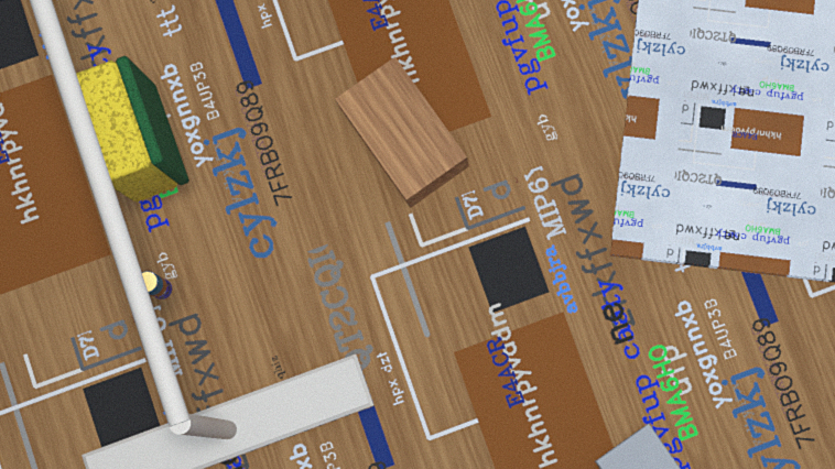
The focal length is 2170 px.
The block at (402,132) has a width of 4.1 cm.
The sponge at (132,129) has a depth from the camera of 107.8 cm.
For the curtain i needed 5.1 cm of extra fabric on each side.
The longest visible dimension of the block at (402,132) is 7.4 cm.
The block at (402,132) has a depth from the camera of 120.4 cm.
